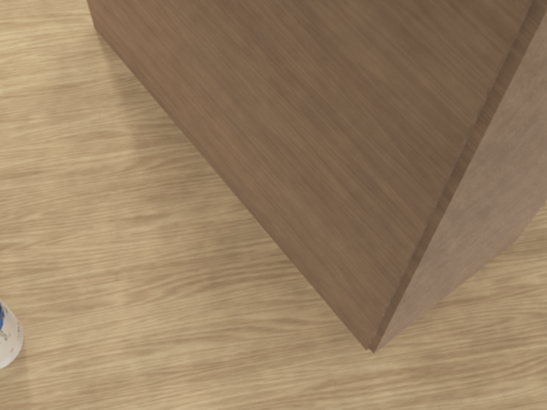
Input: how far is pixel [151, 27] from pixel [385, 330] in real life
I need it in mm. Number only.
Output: 351
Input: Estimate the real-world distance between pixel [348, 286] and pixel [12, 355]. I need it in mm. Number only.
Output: 323
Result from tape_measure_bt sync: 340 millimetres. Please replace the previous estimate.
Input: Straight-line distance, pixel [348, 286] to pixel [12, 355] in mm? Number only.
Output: 340
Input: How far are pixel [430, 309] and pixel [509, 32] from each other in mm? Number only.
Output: 514
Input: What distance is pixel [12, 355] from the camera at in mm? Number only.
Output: 783
